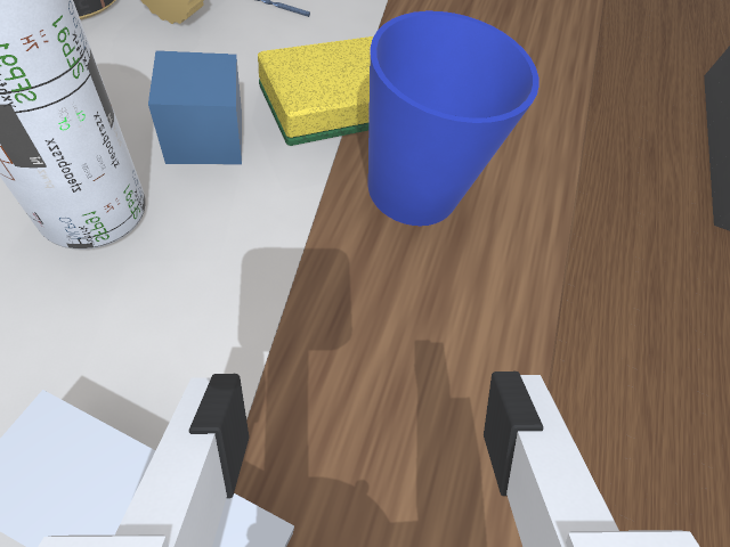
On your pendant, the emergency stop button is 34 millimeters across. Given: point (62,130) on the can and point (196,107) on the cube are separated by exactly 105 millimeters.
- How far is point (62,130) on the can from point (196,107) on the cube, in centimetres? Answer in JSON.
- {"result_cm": 10.5}
